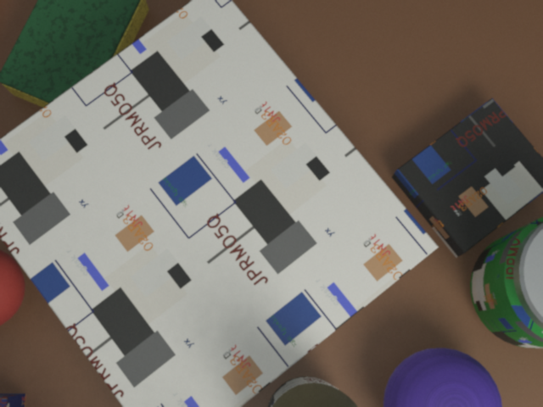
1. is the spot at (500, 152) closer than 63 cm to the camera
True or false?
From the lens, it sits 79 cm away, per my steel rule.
False
